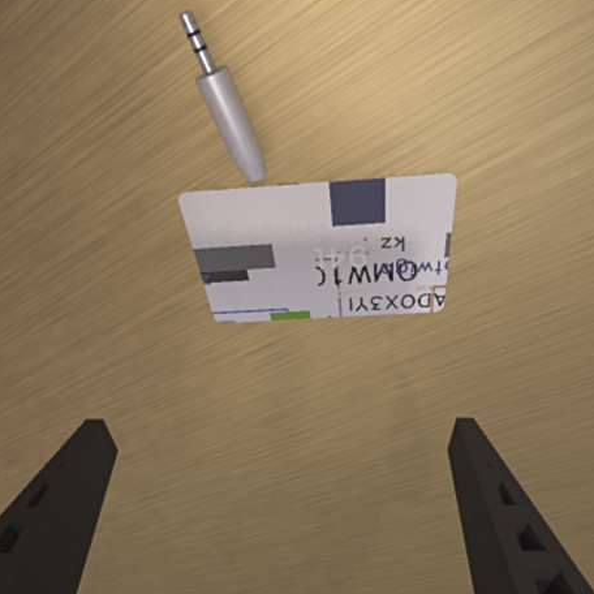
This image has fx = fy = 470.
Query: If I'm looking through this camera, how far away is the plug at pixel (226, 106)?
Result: 0.125 m.
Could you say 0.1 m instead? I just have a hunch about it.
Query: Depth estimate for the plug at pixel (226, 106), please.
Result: 0.125 m.
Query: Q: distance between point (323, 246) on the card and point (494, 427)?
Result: 0.127 m.
